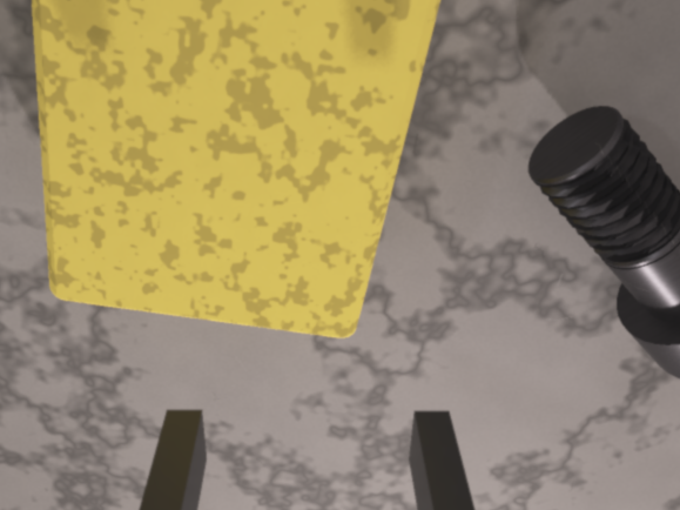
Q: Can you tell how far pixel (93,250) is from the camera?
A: Approximately 12.2cm.
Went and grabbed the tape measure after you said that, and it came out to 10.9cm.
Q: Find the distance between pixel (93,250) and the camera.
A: 10.9cm.
